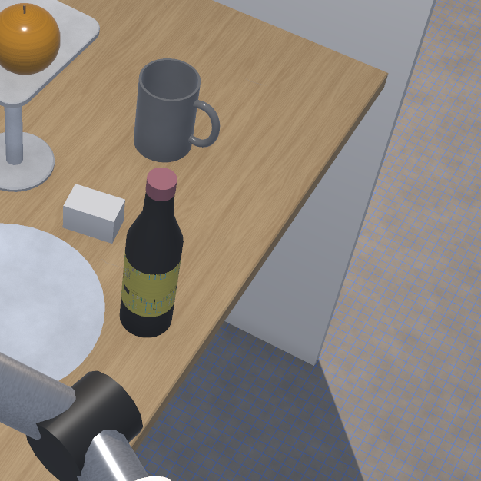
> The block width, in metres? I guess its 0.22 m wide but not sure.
0.07 m.
